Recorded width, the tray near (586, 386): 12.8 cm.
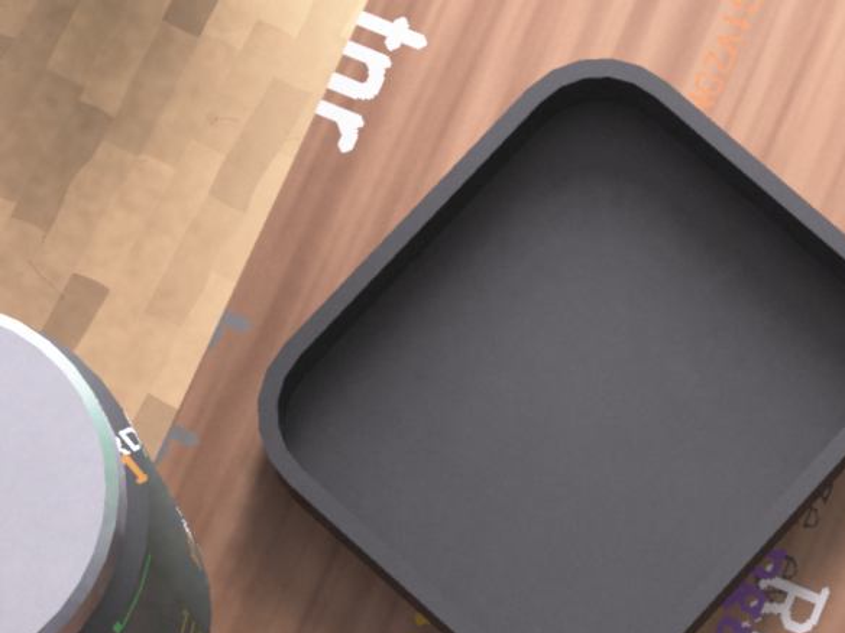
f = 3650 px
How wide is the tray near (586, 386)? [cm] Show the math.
Actual size: about 12.8 cm (given)
There's nothing to calculate: the width is 12.8 cm.
